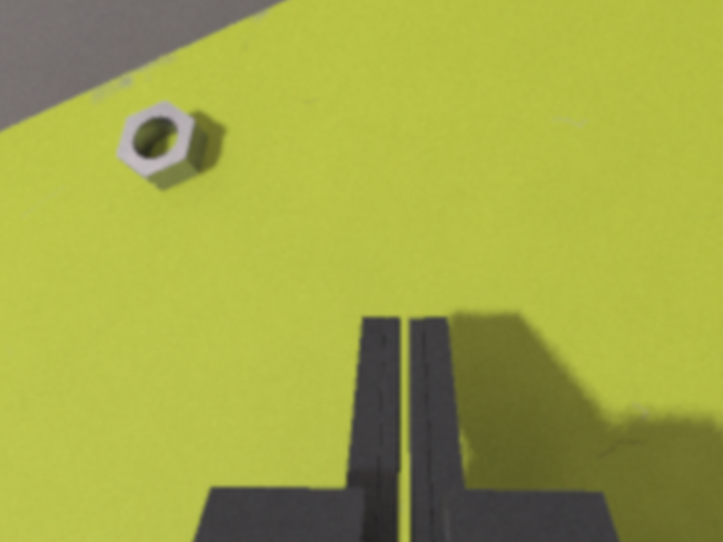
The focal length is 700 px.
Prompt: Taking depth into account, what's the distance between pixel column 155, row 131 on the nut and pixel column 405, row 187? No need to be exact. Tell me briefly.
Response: 5 cm

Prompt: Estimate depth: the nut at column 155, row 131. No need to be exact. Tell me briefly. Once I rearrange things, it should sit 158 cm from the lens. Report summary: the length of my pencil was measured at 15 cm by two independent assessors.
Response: That's 12 cm.

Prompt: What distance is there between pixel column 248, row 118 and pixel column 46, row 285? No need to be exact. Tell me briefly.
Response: 5 cm

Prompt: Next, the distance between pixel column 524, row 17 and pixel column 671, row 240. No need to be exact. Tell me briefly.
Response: I'd say 5 cm.

